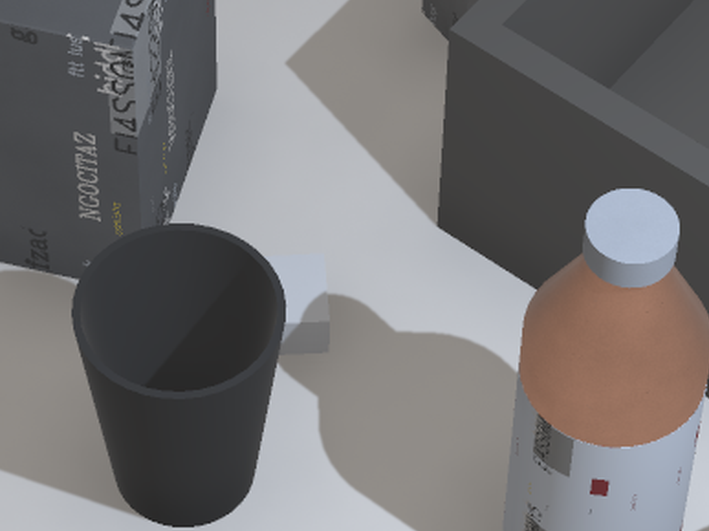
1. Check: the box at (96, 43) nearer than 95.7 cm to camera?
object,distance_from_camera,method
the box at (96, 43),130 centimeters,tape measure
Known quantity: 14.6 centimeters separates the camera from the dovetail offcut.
No.
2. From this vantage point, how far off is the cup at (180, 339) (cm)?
That's 135.6 cm.
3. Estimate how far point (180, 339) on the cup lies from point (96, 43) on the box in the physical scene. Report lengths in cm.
I get 12.4 cm.
